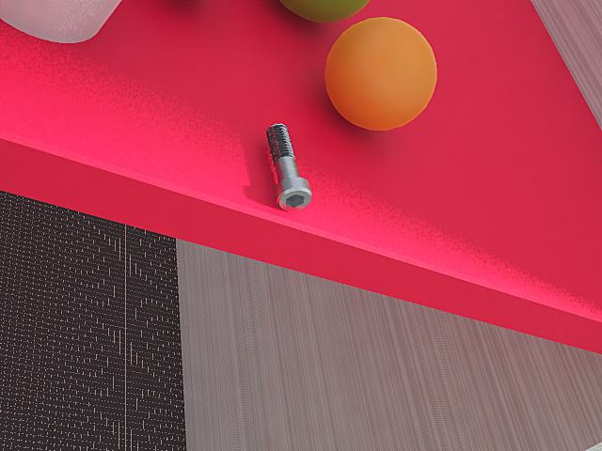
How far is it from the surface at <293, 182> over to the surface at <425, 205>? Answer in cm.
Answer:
Approximately 10.4 centimetres.
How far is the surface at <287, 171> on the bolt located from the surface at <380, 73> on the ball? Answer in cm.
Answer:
My estimate is 7.6 centimetres.
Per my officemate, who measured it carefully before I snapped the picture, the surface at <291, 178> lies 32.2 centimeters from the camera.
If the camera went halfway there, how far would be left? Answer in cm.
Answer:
That would be 16.1 centimetres.
